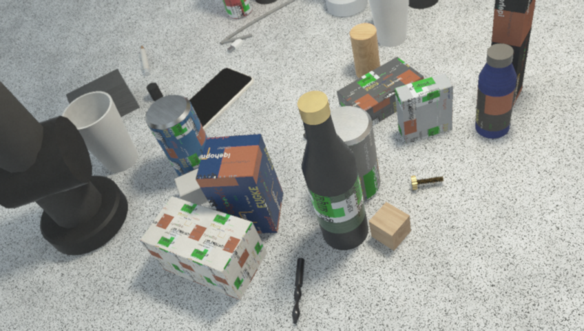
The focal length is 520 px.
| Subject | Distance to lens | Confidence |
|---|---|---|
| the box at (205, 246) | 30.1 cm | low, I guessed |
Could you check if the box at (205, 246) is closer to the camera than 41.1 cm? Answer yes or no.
No
